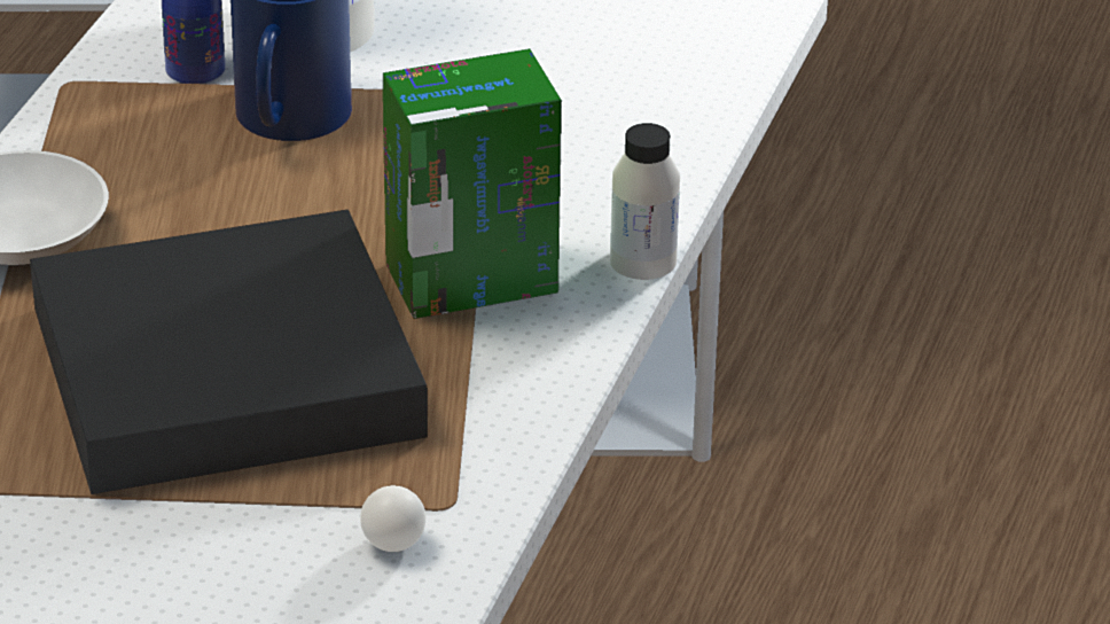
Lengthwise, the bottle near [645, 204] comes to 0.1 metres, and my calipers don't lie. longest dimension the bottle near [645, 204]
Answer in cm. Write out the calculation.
Real span ≈ 10.0 cm (from the question)
Answer: 10.0 cm
